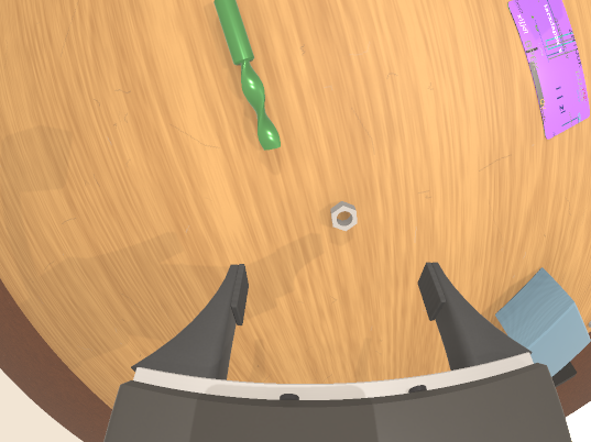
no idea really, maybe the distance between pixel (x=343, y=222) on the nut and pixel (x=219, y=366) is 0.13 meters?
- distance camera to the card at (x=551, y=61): 0.1 meters.
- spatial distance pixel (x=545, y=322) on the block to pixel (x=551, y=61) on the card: 0.17 meters.
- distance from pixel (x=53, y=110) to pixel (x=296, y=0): 0.16 meters.
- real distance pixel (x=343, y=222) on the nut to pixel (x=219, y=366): 0.1 meters.
